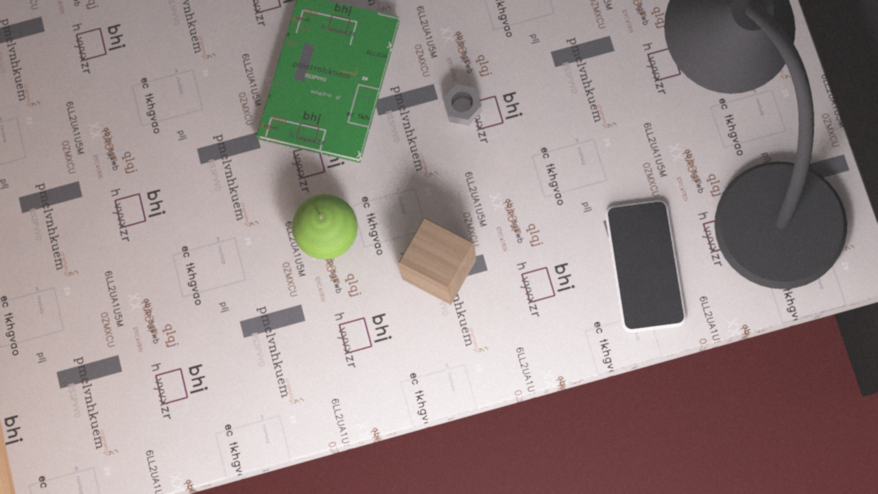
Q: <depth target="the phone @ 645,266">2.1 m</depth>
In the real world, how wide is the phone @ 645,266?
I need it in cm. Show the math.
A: Distance from the camera = 210.0 cm (from the question)
Edge pixels: (613, 271), (676, 261)
Size in the image = √((676 - 613)² + (271 - 261)²) = 64 px
Focal length ≈ 1760 px
Real size = distance from the camera · size in the image / focal length = 210.0 · 64 / 1760 = 7.6 cm
